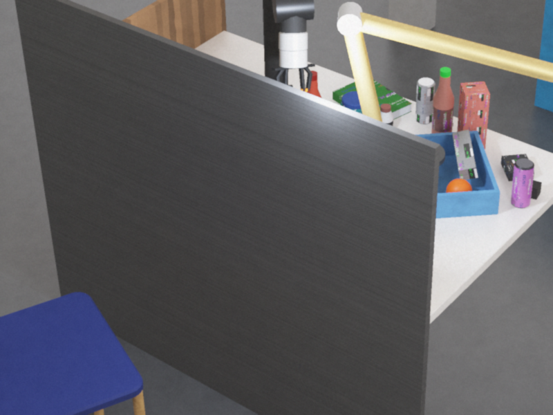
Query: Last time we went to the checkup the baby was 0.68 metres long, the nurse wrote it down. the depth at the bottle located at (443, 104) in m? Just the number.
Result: 3.83
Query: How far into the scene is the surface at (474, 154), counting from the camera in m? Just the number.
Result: 3.83
